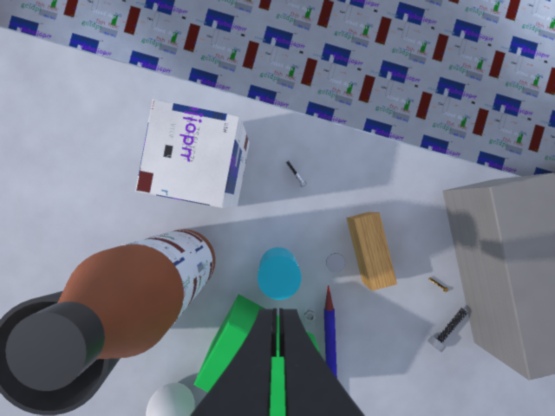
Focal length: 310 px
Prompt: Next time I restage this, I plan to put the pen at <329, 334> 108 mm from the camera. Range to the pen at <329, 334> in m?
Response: 0.292 metres

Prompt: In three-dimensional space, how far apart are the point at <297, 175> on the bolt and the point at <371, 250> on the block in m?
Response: 0.098 metres

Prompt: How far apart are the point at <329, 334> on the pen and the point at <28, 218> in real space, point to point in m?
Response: 0.311 metres

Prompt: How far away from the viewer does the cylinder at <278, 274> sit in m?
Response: 0.251 metres

